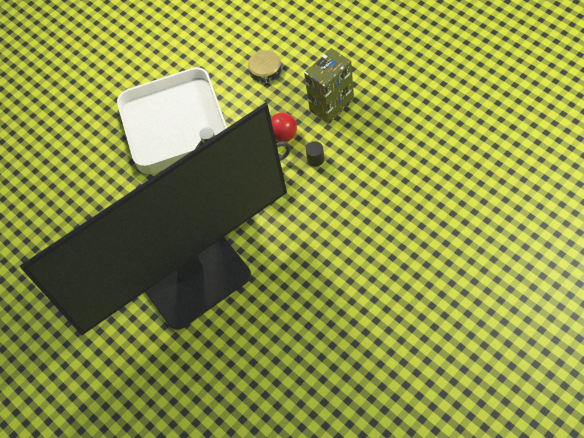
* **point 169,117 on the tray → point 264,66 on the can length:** 0.3 m.
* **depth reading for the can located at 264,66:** 2.2 m.
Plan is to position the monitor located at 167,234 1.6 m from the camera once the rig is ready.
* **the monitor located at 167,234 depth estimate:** 1.7 m.
